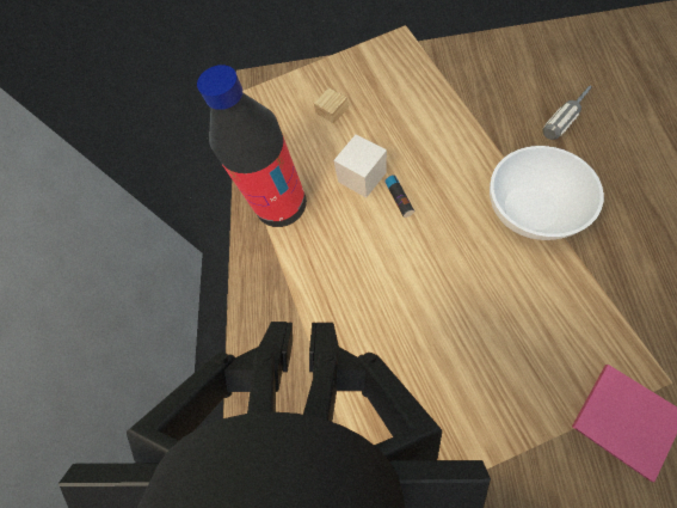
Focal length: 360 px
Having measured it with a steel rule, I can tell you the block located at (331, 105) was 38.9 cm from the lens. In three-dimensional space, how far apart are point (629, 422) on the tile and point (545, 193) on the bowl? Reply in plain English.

It comes to 19.7 cm.

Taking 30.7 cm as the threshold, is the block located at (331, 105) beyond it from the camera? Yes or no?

Yes.

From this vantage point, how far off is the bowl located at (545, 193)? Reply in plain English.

That's 33.5 cm.

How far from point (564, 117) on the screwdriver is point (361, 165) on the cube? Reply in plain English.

20.4 cm

